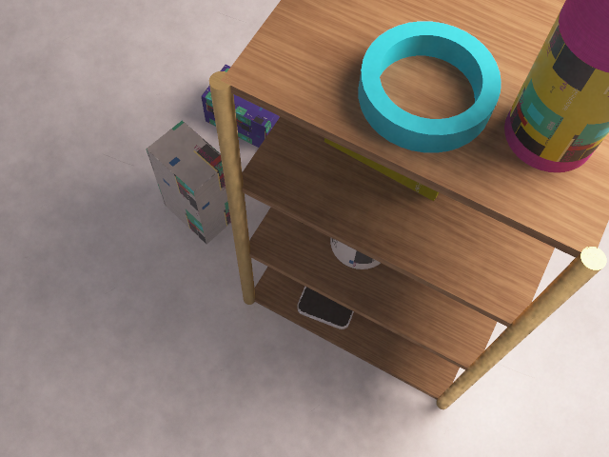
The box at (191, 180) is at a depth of 88 centimetres.
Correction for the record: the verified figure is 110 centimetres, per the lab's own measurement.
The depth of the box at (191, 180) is 110 centimetres.
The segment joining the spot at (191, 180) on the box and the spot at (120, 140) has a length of 34 centimetres.
